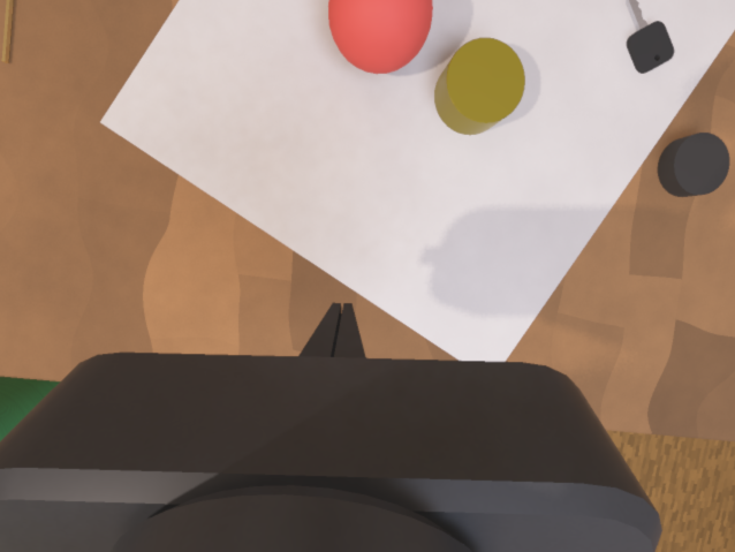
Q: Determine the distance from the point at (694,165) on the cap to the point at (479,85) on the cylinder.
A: 16.1 cm
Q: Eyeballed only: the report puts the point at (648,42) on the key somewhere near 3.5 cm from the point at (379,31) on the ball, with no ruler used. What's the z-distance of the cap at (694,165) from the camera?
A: 24.8 cm
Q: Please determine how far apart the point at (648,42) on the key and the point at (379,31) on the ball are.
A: 19.2 cm
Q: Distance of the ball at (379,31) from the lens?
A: 18.4 cm
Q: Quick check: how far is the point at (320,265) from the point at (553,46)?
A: 20.9 cm
